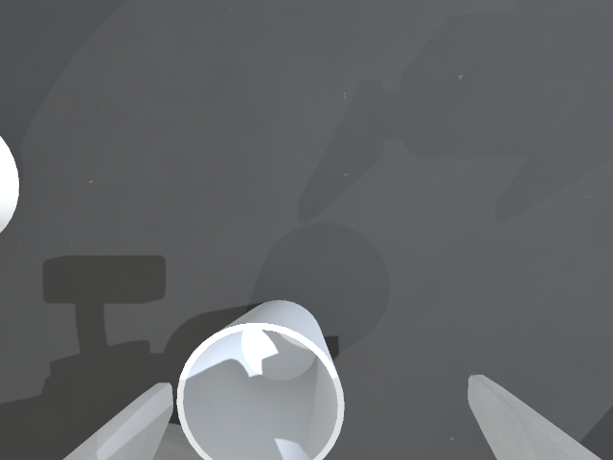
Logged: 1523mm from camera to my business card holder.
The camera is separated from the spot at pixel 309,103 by 262mm.
